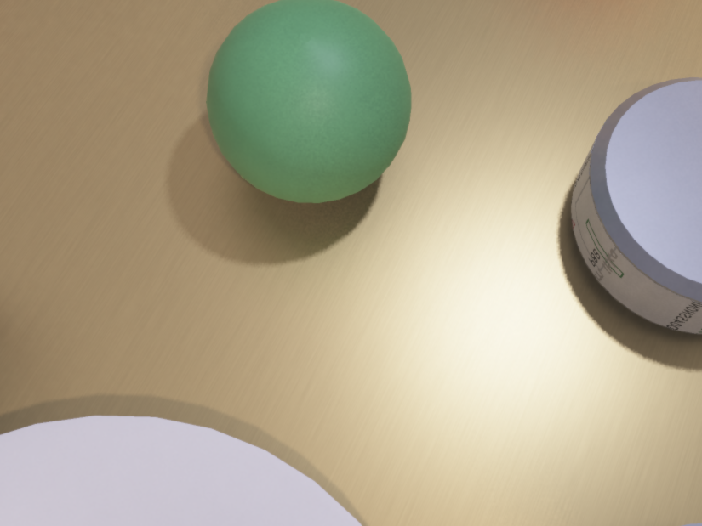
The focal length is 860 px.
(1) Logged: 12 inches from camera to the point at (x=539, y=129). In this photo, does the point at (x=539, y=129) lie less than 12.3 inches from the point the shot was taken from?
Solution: yes
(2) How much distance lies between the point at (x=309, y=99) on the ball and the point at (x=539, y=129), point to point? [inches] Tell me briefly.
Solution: Straight line: 4 inches.
